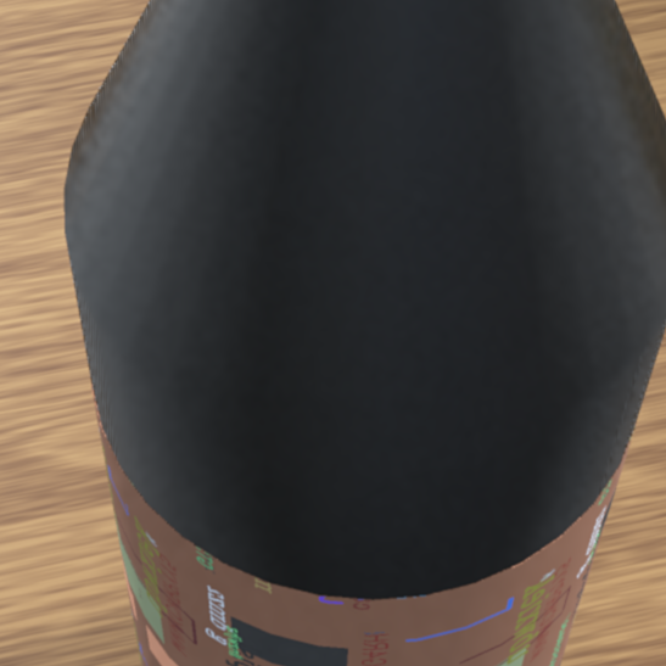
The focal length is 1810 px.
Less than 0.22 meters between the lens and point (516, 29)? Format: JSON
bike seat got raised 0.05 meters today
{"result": true}
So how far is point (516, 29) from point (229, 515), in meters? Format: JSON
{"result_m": 0.07}
